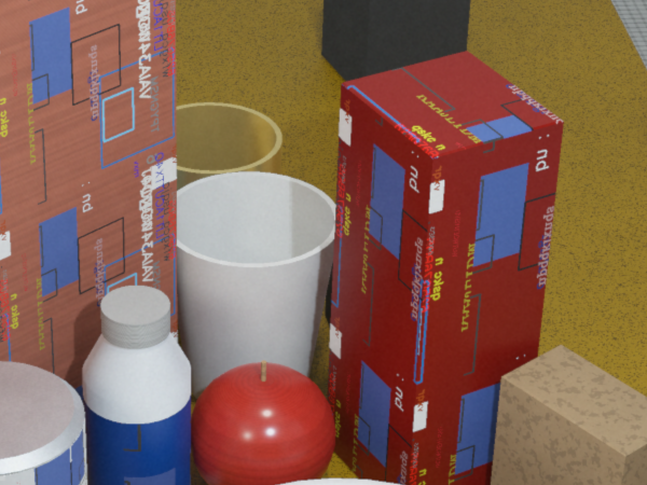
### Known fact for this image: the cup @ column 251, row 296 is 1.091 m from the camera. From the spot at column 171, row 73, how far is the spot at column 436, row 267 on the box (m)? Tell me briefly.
0.166 m

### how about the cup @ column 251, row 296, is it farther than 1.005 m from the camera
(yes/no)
yes

